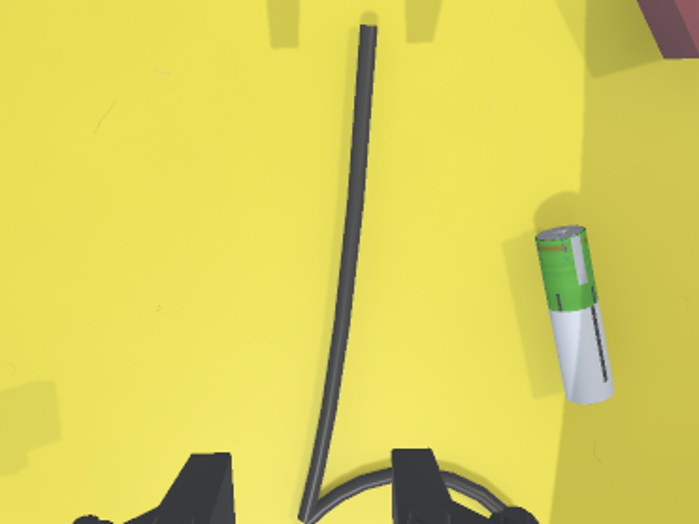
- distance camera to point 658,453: 32.1 cm
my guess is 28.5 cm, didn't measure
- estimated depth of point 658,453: 32.1 cm
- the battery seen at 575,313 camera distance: 28.8 cm
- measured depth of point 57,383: 31.2 cm
